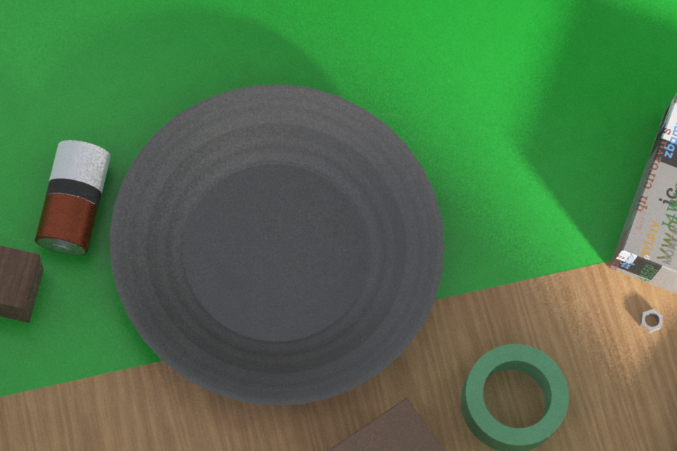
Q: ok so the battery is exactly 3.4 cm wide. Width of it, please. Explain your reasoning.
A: True size = 3.4 cm (your figure)
Answer: 3.4 cm
